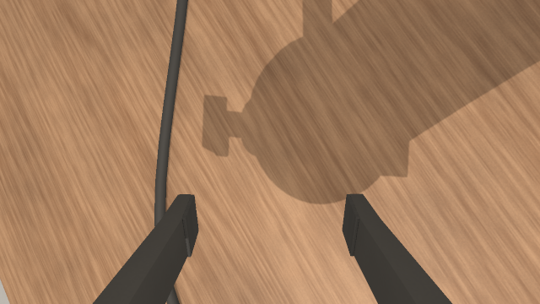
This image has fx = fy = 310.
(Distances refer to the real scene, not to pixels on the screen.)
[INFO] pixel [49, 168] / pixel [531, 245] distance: 28.9 centimetres.
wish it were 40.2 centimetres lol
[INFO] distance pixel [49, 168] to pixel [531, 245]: 28.9 centimetres.
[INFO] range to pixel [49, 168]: 22 centimetres.
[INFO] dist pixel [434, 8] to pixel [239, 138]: 12.7 centimetres.
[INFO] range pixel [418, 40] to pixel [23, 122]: 26.8 centimetres.
